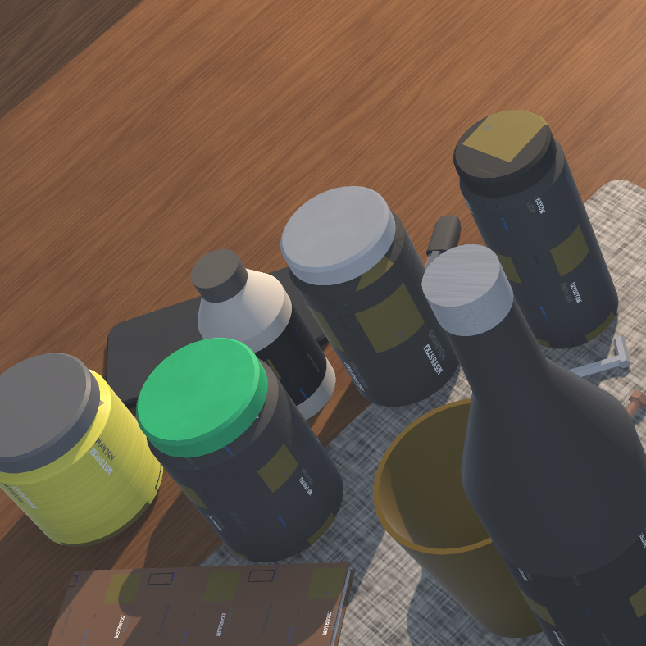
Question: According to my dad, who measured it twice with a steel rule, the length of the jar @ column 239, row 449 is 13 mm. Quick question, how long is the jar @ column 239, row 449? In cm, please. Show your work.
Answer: 13 mm can't be right, so I'll go by the picture.
Depth ≈ 87.1 cm
Endpoints: (168, 357), (315, 540)
Size in pixels = sqrt((315 - 168)^2 + (540 - 357)^2) = 235 px
Focal length ≈ 1560 px
Physical size = depth * size in pixels / focal length = 87.1 * 235 / 1560 = 13.1 cm
